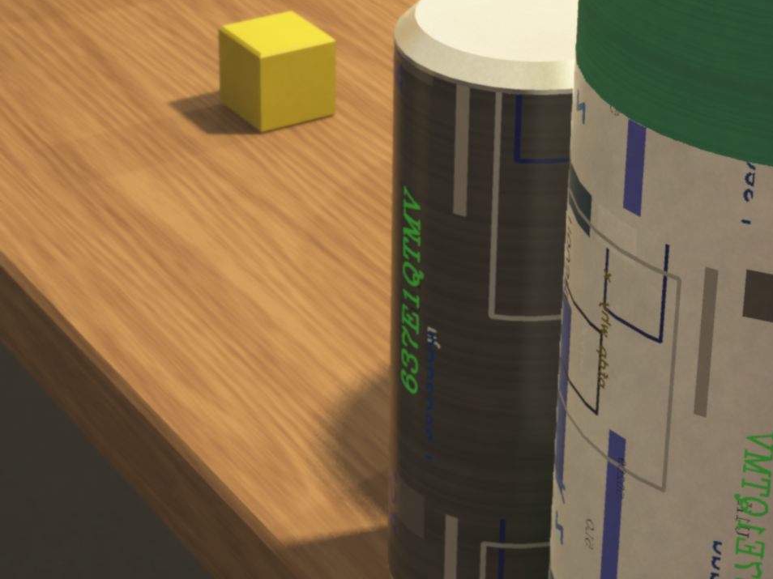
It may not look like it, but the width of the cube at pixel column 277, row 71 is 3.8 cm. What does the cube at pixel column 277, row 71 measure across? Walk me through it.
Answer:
Real size = 3.8 cm (your figure)
Answer: 3.8 cm
